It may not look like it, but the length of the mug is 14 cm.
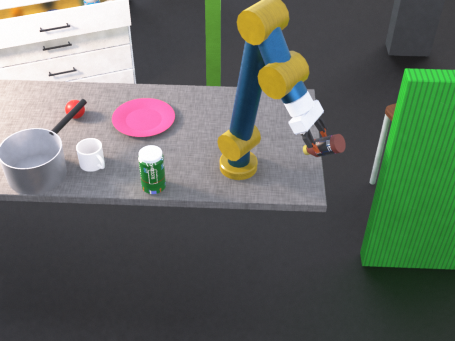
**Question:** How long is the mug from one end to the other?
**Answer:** 14 cm

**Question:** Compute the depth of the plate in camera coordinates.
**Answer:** 282 cm

